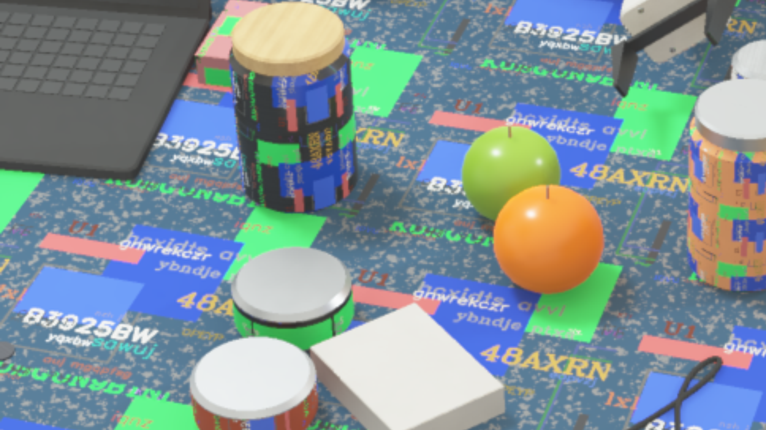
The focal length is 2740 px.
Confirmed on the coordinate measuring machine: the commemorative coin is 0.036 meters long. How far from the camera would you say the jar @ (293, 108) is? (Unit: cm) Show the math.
Physical size ≈ 15.6 cm
Edges: (284, 4), (305, 213)
Apparent size = √((305 − 284)² + (213 − 4)²) = 210 px
Depth = focal length × physical size ÷ apparent size = 2740 × 15.6 ÷ 210 = 203.5 cm
